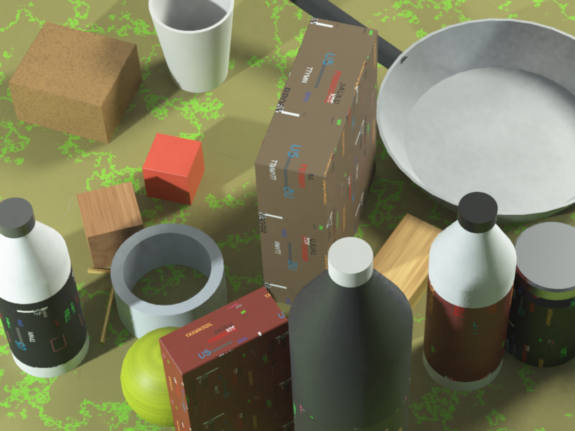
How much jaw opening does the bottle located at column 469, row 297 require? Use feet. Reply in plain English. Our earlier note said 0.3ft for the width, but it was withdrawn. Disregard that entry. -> The bottle located at column 469, row 297 has a width of 0.2ft.
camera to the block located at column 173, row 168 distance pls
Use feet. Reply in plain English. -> The camera sees the block located at column 173, row 168 at a depth of 4.7ft.
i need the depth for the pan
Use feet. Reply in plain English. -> The pan sits 5.1ft from the camera.
